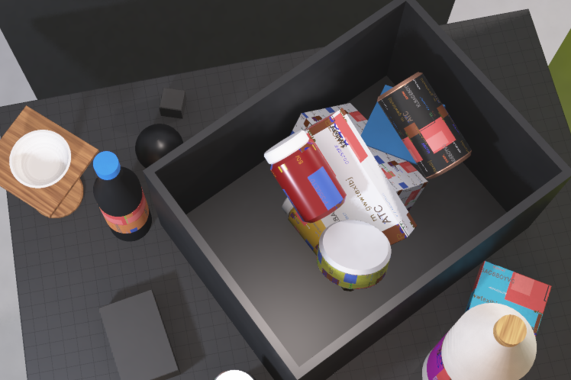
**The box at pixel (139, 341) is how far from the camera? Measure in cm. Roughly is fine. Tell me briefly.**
129 centimeters from the camera.

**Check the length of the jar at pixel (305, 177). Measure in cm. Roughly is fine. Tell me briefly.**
My estimate is 10 centimeters.

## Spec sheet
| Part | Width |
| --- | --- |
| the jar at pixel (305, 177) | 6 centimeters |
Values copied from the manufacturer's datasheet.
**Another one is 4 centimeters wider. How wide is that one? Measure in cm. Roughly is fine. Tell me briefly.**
That would be 10 centimeters.

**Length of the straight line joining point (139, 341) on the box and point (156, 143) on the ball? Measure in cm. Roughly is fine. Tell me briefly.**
I get 27 centimeters.

